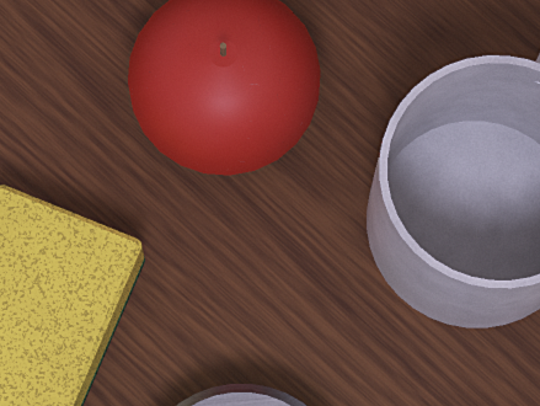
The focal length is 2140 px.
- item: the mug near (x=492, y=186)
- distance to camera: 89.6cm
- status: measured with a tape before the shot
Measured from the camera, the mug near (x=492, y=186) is 89.6cm away.
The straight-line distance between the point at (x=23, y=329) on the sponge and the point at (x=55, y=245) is 3.6cm.
